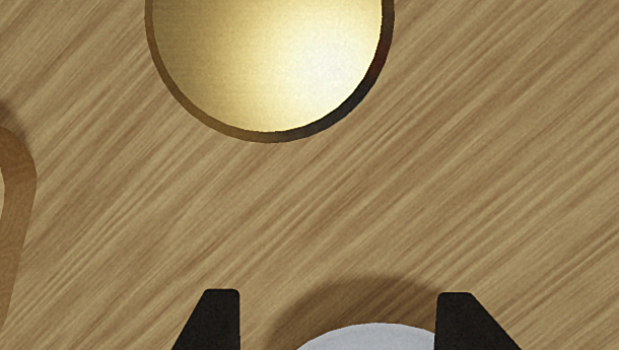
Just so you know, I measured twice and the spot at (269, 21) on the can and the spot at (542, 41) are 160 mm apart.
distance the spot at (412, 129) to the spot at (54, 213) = 199 mm
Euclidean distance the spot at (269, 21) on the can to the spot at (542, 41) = 160 mm
